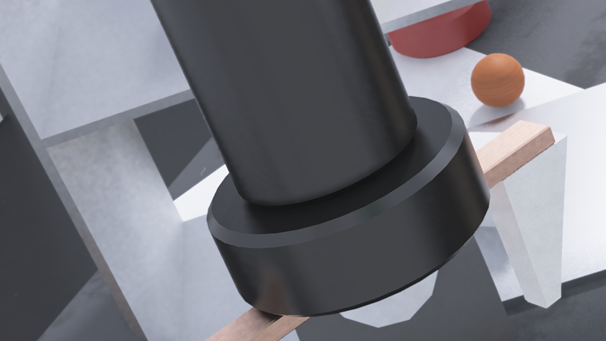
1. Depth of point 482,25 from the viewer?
About 136.1 cm
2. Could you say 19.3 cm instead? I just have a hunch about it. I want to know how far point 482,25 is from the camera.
About 136.1 cm
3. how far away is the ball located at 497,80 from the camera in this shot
About 123.7 cm
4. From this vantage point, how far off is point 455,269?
About 87.6 cm
